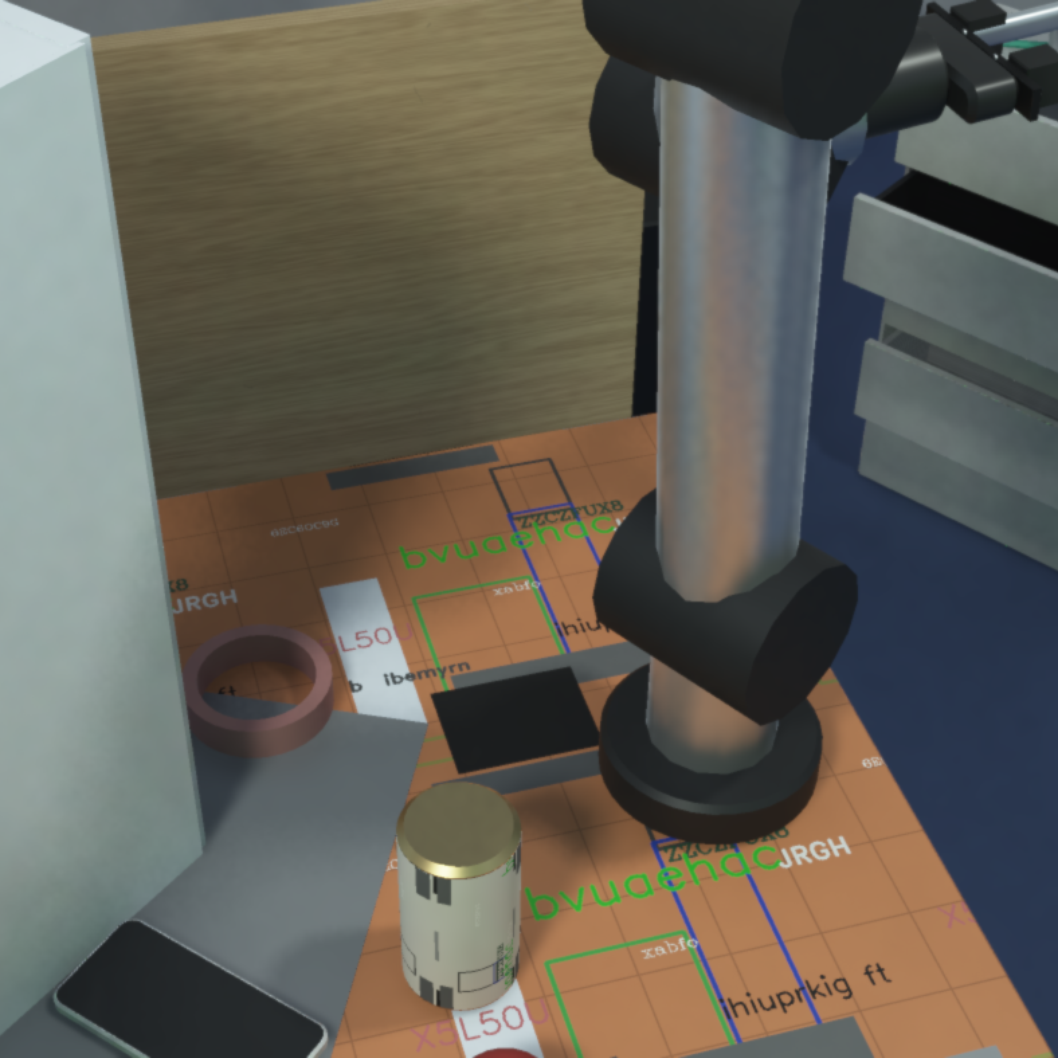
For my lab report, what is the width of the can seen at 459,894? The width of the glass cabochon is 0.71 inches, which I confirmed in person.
The can seen at 459,894: about 2.5 inches.
